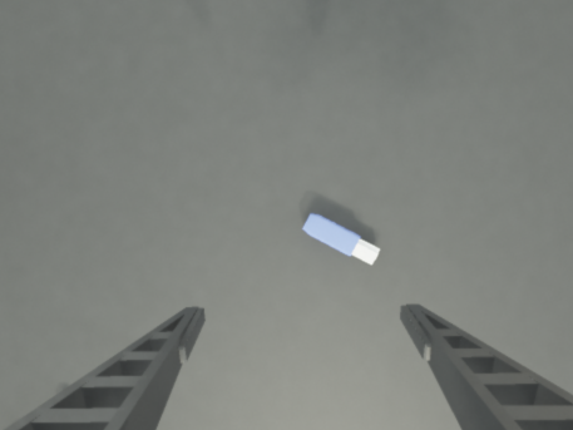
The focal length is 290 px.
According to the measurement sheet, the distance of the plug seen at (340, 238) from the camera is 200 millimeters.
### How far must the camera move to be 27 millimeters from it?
173 millimeters

